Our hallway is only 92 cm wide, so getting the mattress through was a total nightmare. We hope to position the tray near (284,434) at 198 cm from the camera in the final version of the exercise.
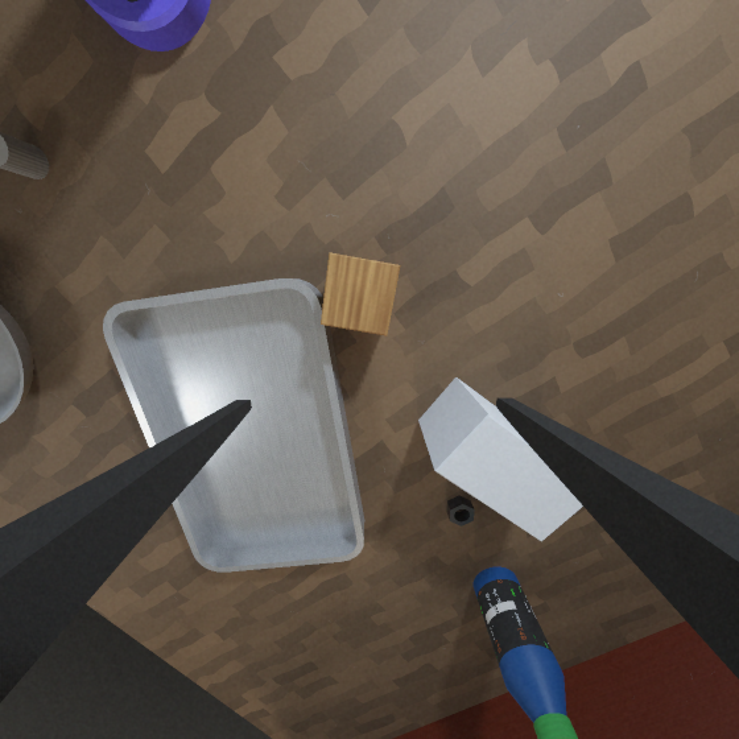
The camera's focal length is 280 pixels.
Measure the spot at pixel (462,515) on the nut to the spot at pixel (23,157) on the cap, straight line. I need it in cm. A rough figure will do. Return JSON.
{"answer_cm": 49}
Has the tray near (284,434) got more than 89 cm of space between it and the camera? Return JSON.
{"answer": false}
